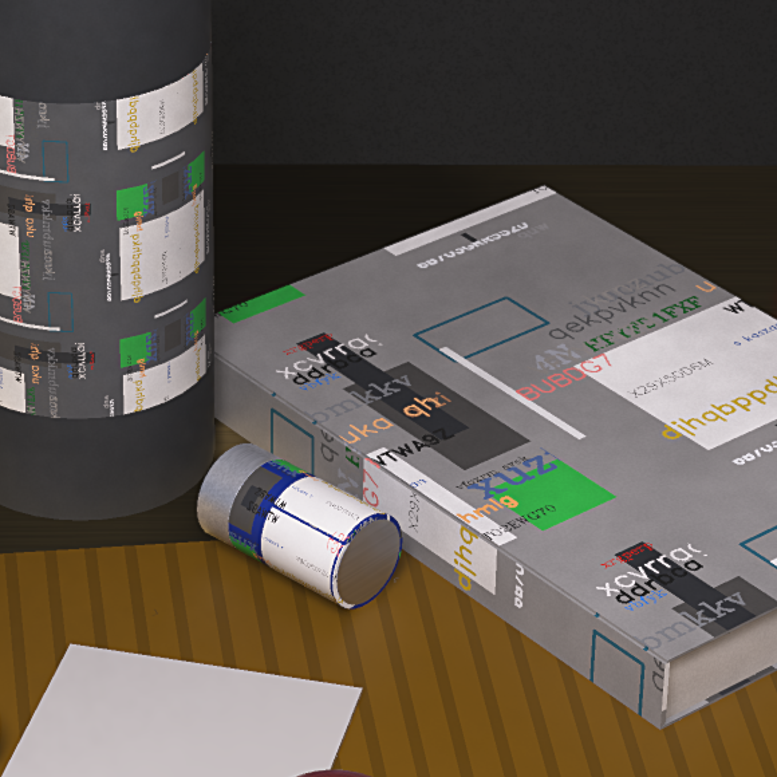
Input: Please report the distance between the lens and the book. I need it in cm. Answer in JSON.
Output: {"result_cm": 121}
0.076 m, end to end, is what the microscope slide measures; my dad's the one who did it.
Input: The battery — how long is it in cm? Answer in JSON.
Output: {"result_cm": 6.9}
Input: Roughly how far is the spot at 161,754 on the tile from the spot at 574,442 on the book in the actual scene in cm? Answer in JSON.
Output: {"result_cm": 19.3}
